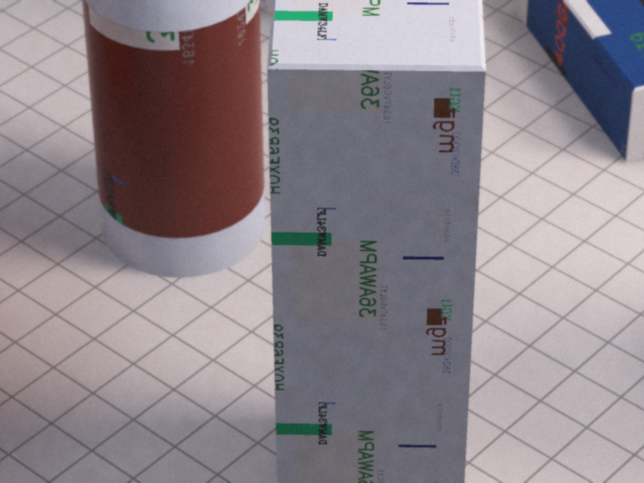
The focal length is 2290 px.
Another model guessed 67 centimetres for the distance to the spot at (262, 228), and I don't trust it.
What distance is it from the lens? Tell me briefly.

Around 67.6 centimetres.

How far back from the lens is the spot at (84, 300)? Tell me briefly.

About 65.6 centimetres.

